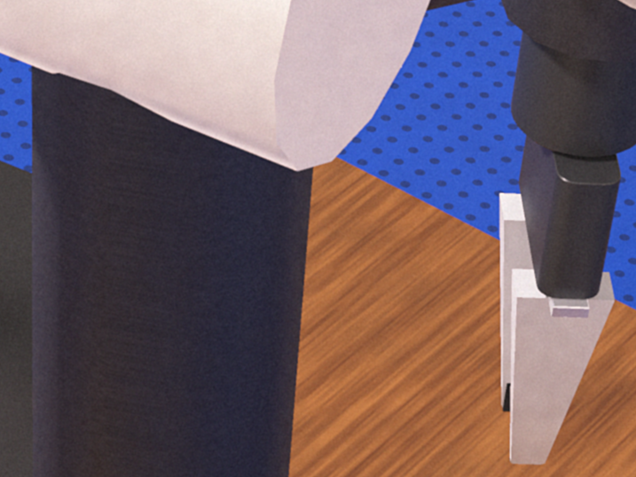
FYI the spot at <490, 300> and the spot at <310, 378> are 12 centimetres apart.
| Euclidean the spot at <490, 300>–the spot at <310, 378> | 12 centimetres. |
